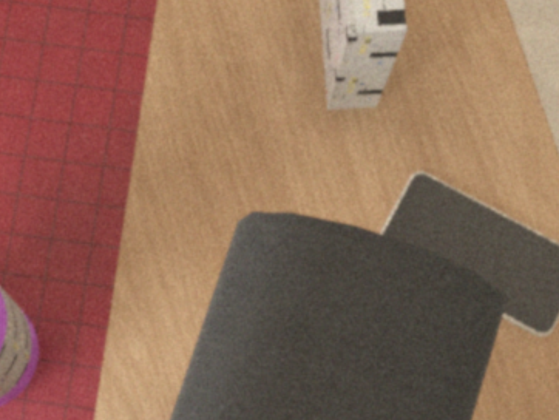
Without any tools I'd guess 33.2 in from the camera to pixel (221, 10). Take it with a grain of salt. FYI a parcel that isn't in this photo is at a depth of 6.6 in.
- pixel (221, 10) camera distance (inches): 41.5
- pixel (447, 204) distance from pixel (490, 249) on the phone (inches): 1.9
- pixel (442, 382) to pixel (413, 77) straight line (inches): 26.1
